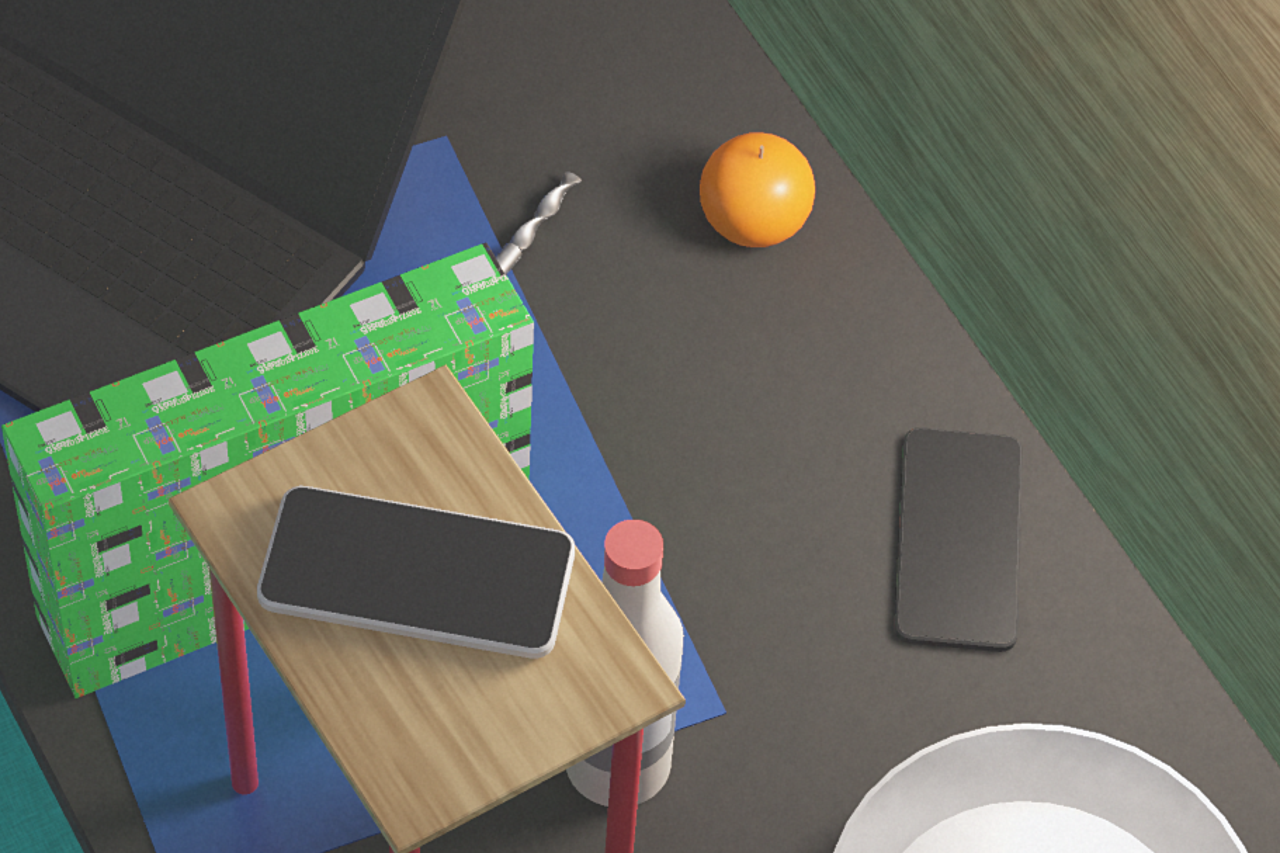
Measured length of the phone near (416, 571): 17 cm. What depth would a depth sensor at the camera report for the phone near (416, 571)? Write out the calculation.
Real span ≈ 17.0 cm (from the question)
Endpoints: (269, 545), (563, 597)
Span in the image = √((563 − 269)² + (597 − 545)²) = 299 px
Focal length ≈ 3700 px
Depth = focal length × real span / span in the image = 3700 × 17.0 / 299 = 210.4 cm
